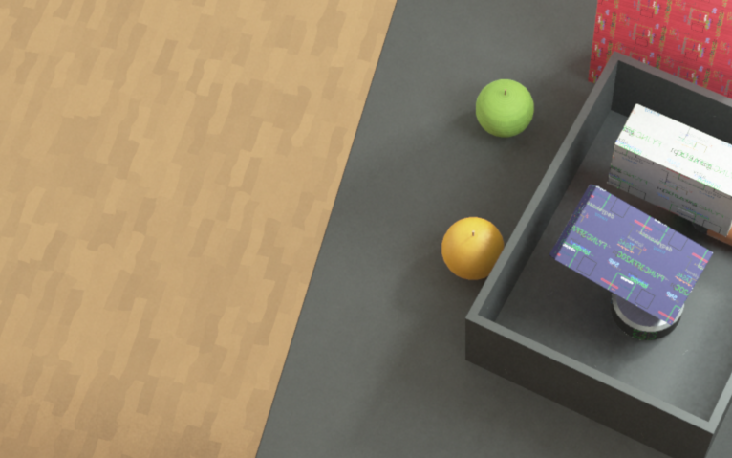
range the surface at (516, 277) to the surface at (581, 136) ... 0.19 m
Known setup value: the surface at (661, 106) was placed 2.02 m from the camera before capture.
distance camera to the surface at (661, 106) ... 2.02 m
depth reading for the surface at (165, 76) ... 3.03 m
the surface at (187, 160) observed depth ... 2.95 m
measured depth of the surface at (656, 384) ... 1.92 m
